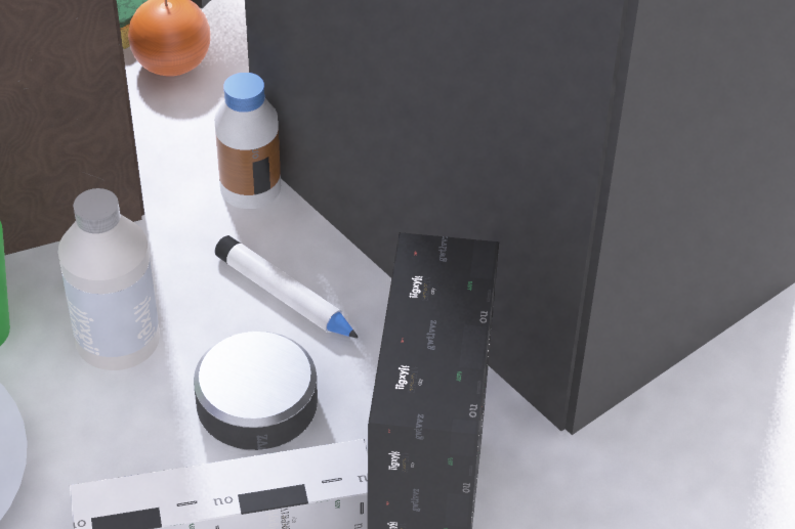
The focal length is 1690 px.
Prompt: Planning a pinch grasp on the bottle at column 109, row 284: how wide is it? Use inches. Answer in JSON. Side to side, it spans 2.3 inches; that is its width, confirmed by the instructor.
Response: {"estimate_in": 2.3}

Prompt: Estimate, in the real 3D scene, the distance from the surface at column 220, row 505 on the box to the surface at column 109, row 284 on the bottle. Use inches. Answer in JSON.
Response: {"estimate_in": 6.7}

